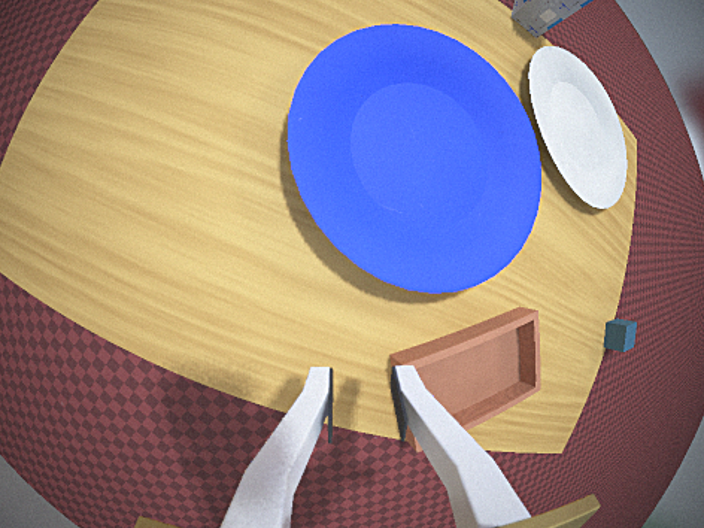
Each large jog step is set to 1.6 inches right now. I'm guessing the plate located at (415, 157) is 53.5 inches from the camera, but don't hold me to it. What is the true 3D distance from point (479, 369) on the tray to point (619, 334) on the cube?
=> 7.5 inches
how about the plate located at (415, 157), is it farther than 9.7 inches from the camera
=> nope
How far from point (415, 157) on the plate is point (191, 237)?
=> 5.9 inches
